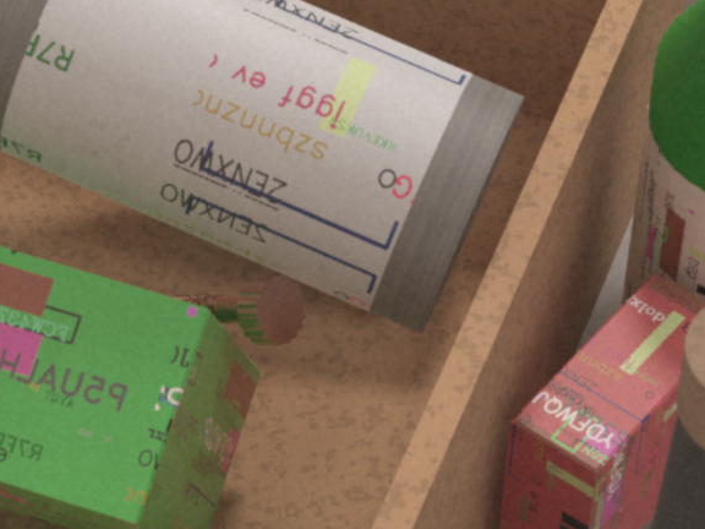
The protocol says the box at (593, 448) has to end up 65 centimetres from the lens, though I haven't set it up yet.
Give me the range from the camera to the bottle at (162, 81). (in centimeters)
94.7 centimetres.
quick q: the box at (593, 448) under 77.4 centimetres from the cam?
No.
